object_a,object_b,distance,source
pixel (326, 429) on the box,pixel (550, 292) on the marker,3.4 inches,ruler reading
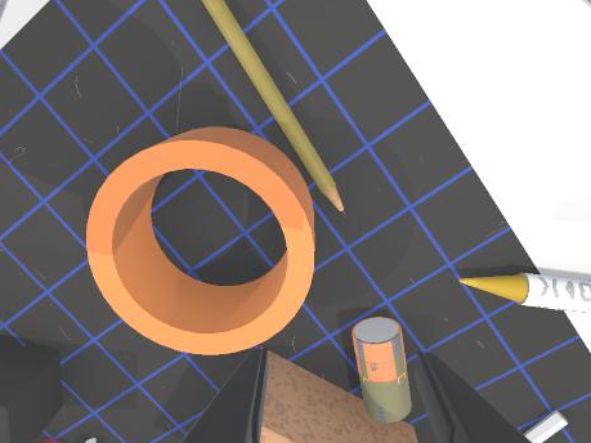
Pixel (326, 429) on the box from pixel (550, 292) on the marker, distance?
Based on your figure, 3.4 inches.

